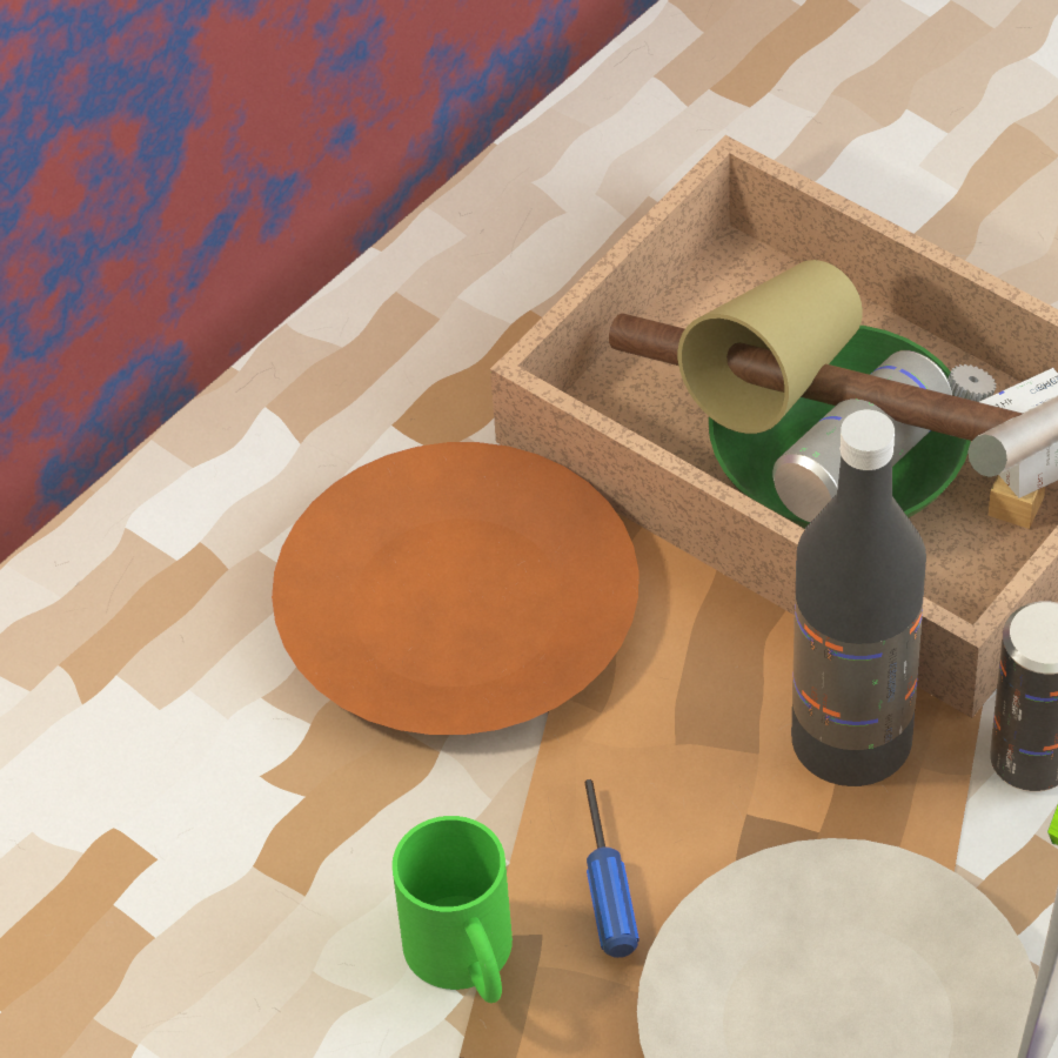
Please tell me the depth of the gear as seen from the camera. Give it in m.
2.36 metres.
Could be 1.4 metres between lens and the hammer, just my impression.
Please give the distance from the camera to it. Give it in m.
2.29 metres.
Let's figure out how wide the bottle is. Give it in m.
0.07 metres.
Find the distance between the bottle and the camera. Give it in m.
2.1 metres.
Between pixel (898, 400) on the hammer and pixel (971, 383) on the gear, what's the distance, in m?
0.08 metres.
